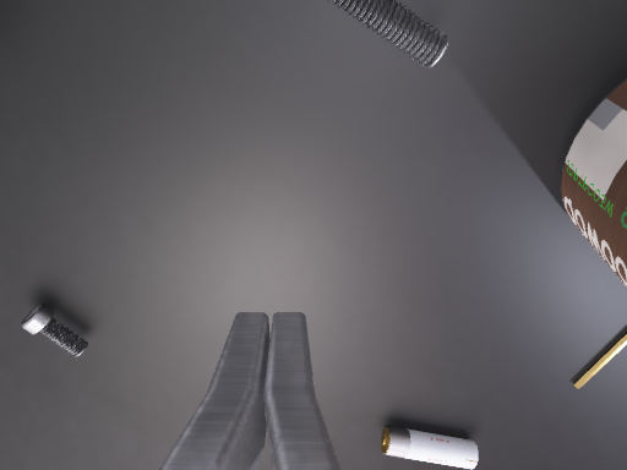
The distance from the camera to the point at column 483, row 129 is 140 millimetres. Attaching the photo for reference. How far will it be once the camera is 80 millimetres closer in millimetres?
60 millimetres

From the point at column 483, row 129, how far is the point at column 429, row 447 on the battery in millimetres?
154 millimetres

